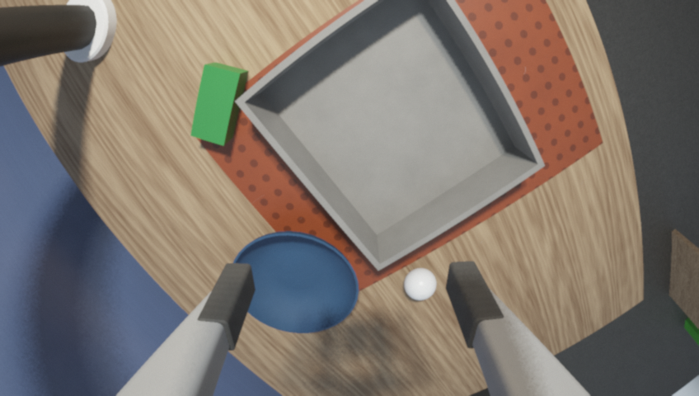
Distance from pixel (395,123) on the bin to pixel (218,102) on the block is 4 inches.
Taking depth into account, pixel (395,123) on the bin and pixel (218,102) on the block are 4 inches apart.
